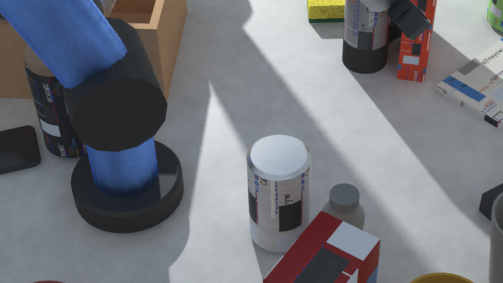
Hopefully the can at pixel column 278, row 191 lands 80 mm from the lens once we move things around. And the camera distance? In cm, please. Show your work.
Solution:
Real size ~ 6.4 cm
Edges: (248, 193), (310, 193)
Size in the image = 310 - 248 = 62 px
Focal length ~ 900 px
Distance from the camera = focal length * real size / size in the image = 900 * 6.4 / 62 = 92.9 cm
